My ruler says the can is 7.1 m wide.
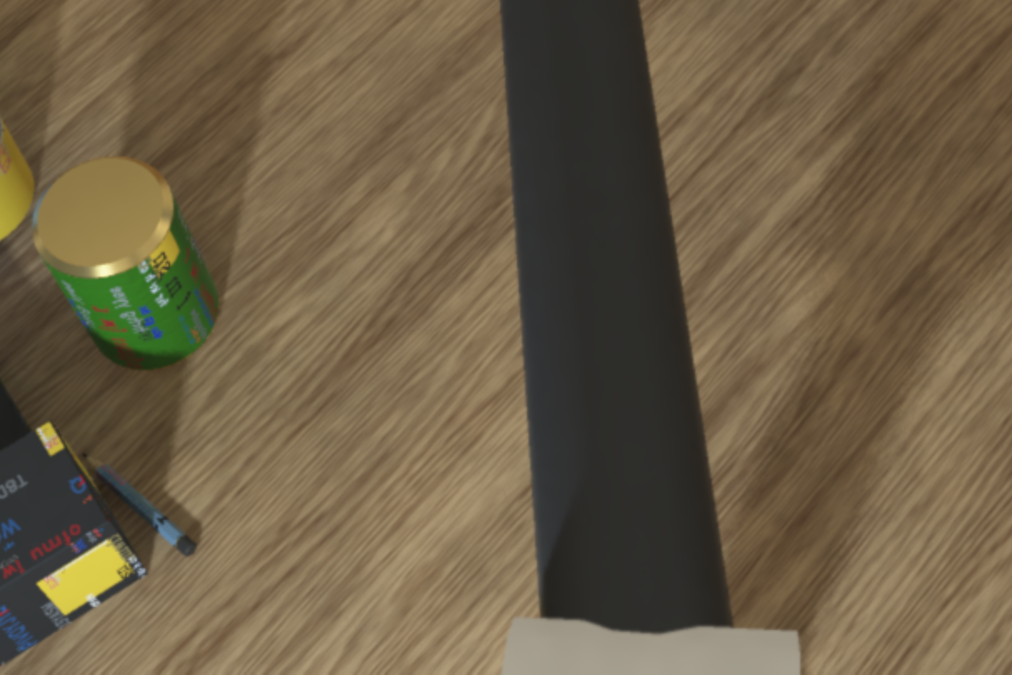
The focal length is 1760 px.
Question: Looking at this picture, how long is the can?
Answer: 12.5 centimetres

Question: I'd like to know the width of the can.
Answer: Roughly 7.1 centimetres. The 7.1 m figure must have the wrong number or unit.

